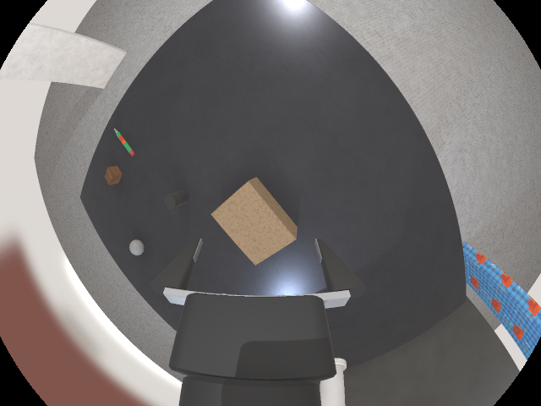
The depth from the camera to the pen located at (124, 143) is 308 mm.
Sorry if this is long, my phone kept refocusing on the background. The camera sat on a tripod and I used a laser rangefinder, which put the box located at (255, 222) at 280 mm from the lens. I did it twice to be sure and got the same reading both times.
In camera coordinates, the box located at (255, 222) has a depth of 280 mm.
